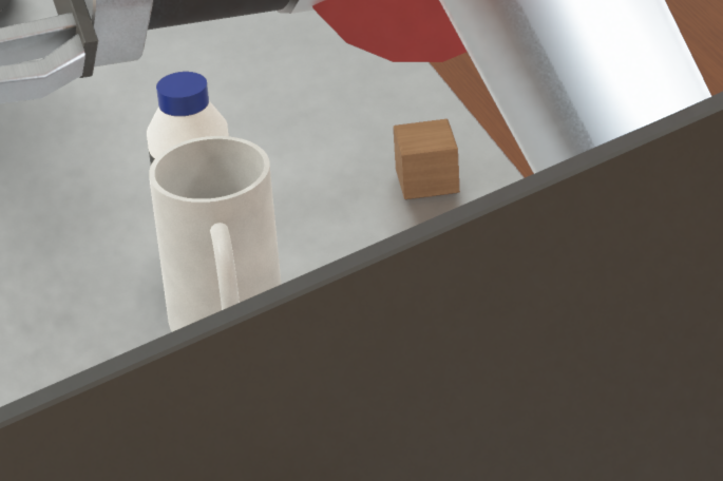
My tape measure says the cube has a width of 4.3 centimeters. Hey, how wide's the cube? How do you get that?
Real size = 4.3 cm, as given
No estimate is needed, so the answer is 4.3 cm.
